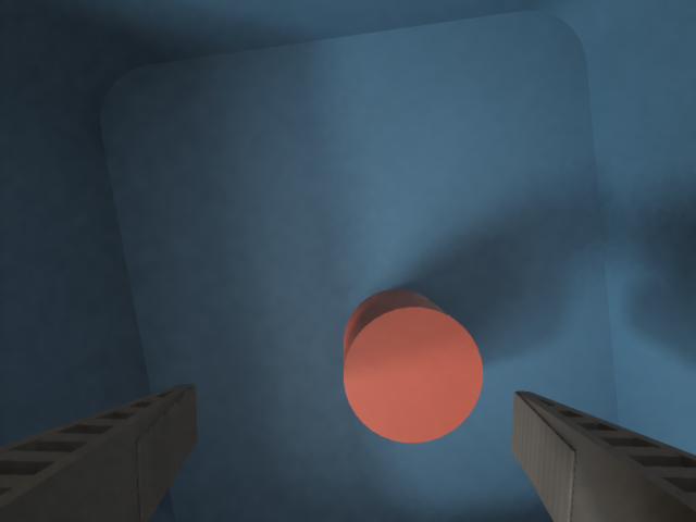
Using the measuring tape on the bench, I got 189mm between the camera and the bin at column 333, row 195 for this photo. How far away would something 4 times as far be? 756mm
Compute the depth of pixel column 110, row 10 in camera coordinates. roughly 140mm
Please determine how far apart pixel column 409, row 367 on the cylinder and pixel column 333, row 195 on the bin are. roughly 93mm
